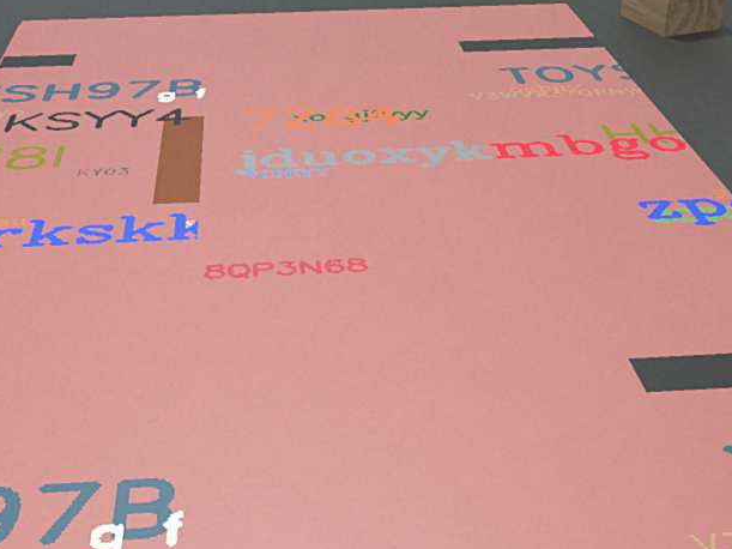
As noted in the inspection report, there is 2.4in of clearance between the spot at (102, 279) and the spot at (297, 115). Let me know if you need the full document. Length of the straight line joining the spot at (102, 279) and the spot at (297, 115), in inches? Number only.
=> 2.4
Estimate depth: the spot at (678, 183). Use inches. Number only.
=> 6.8
